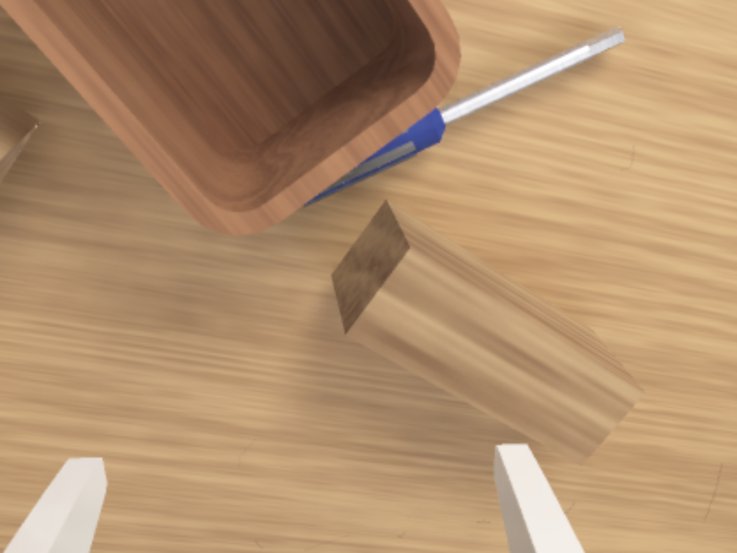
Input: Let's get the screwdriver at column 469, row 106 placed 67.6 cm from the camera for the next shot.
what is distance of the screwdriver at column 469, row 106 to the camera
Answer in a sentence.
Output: The distance between the lens and the screwdriver at column 469, row 106 is 20.6 cm.
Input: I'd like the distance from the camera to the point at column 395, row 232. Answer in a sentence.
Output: The z-distance from the camera to the point at column 395, row 232 is 20.5 cm.
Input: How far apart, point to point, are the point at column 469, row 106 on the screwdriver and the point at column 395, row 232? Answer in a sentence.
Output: Measured point to point, the point at column 469, row 106 on the screwdriver and the point at column 395, row 232 are 3.9 cm apart.
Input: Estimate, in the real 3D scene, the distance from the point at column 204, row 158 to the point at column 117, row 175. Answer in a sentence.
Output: From the point at column 204, row 158 to the point at column 117, row 175 it is 4 cm.
